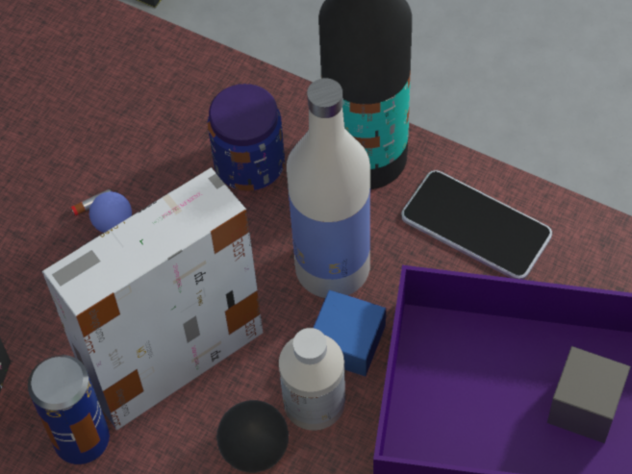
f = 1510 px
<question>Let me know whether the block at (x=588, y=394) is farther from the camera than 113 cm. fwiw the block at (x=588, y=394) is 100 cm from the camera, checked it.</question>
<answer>no</answer>
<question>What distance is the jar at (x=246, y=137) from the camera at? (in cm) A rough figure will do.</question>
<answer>108 cm</answer>
